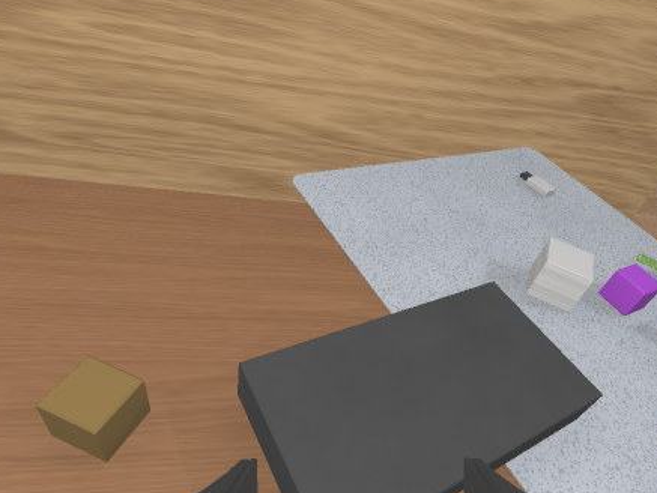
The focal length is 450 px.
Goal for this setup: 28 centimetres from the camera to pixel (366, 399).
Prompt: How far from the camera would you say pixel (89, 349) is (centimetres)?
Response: 25.6

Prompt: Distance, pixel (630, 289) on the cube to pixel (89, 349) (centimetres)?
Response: 38.3

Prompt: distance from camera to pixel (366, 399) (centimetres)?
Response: 22

